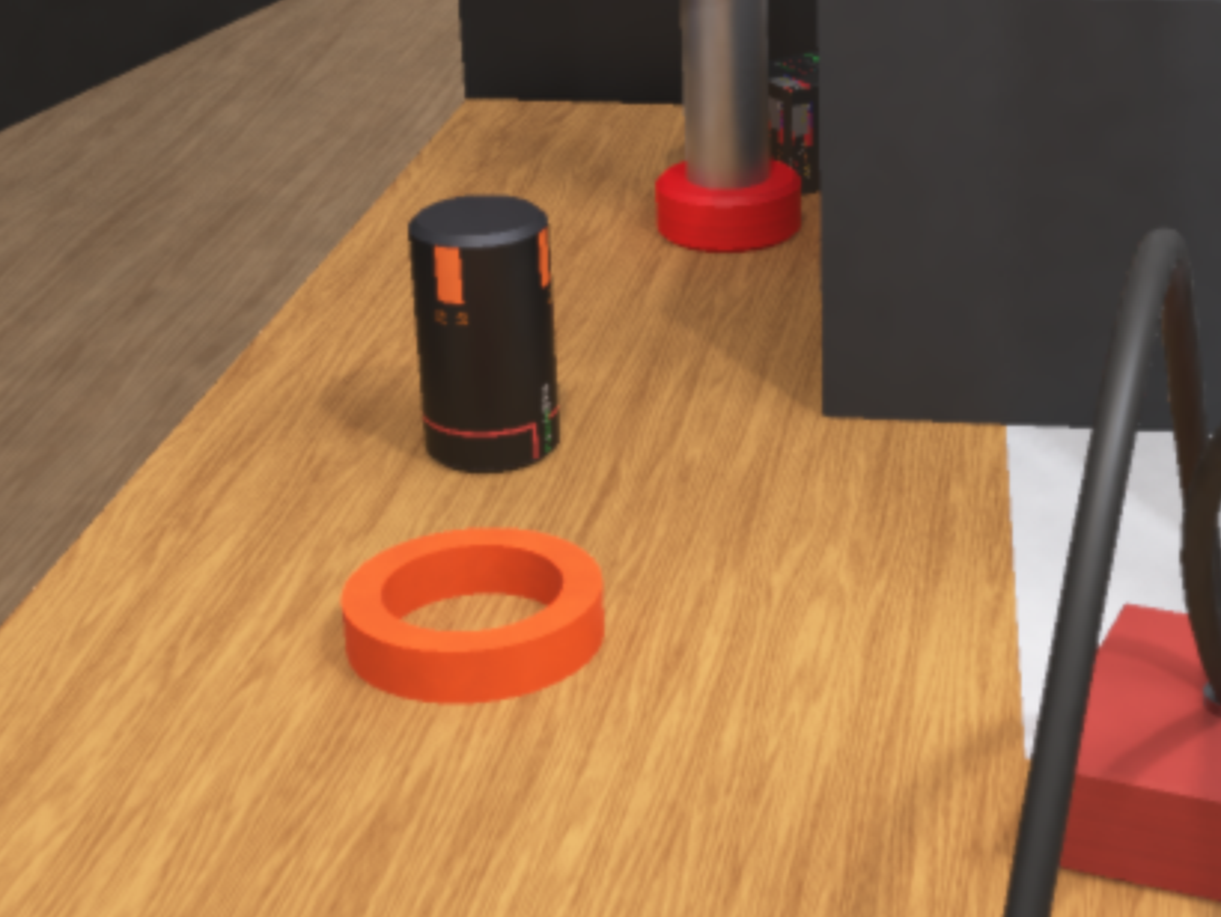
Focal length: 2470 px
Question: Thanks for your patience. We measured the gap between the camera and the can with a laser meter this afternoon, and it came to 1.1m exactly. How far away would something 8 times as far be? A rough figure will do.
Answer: 8.8m

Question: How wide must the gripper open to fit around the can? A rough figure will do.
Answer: Around 0.06m

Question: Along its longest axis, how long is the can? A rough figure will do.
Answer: Around 0.13m

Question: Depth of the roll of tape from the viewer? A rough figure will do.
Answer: Around 0.94m

